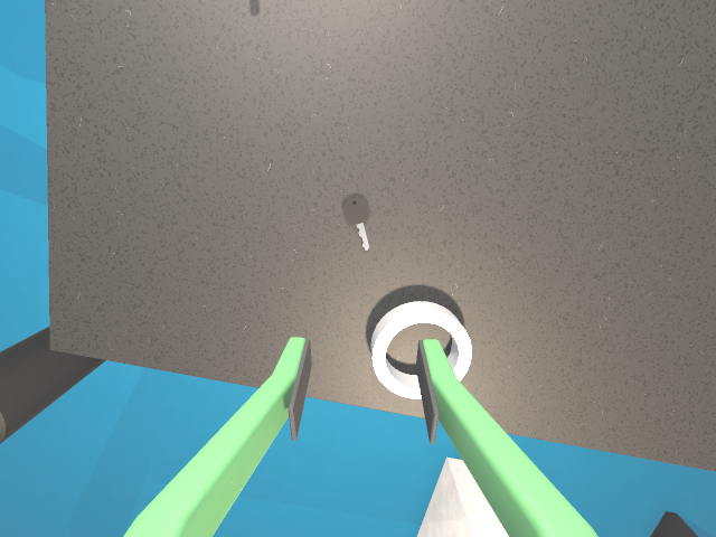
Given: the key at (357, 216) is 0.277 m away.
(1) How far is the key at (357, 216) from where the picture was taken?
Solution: 0.277 m.
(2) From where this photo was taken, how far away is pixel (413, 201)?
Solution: Approximately 0.278 m.
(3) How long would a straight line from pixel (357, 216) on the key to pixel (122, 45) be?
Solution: Approximately 0.205 m.
